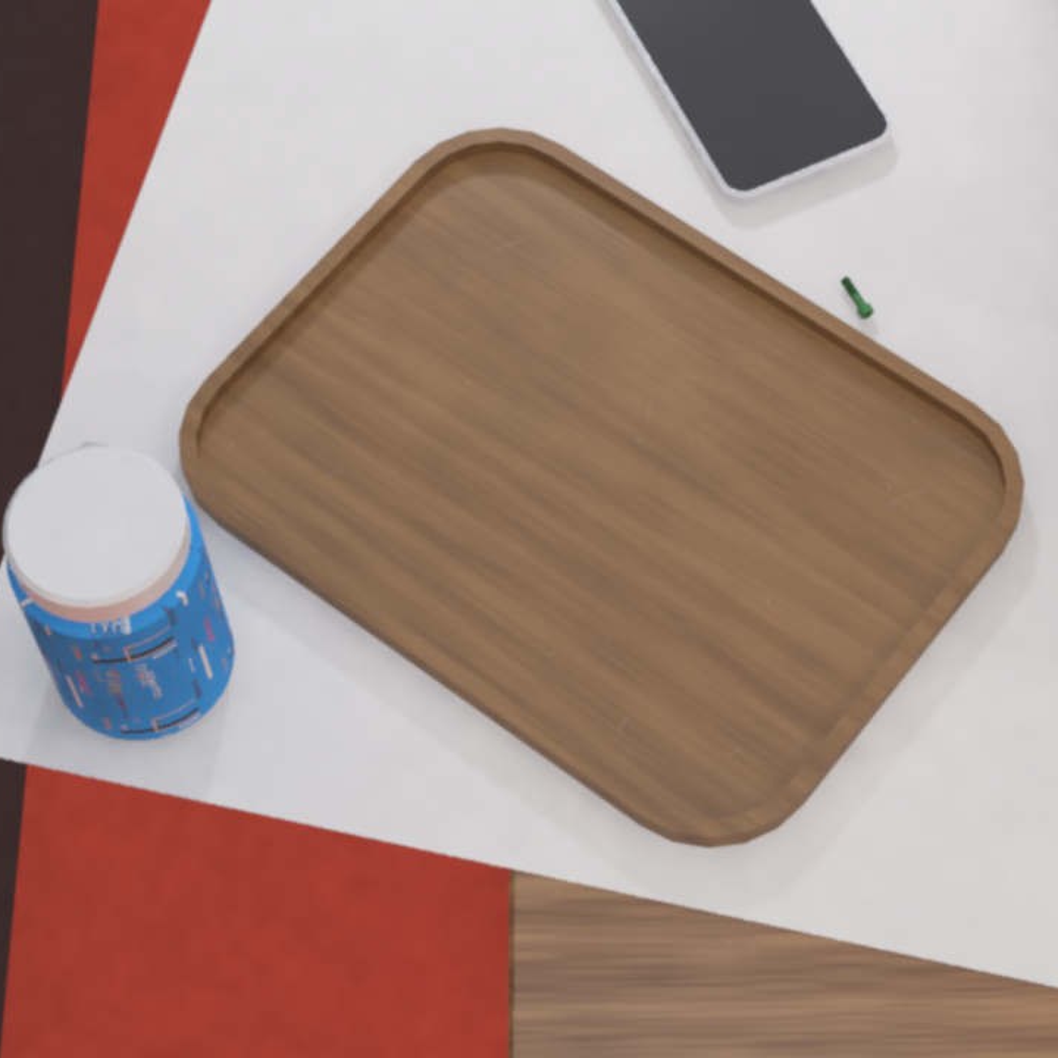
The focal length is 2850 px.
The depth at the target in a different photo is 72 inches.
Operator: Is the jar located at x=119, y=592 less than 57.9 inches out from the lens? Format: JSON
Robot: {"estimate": true}
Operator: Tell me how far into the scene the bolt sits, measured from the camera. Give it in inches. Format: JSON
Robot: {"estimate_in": 42.9}
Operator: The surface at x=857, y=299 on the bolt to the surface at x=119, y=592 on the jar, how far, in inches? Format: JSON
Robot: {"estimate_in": 12.8}
